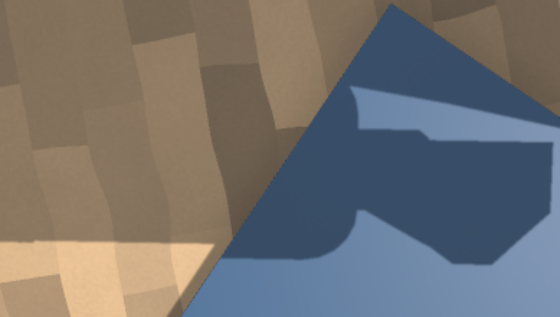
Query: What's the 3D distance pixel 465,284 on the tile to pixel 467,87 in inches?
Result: Approximately 1.5 in
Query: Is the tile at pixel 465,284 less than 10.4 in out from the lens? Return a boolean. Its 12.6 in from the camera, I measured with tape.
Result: False
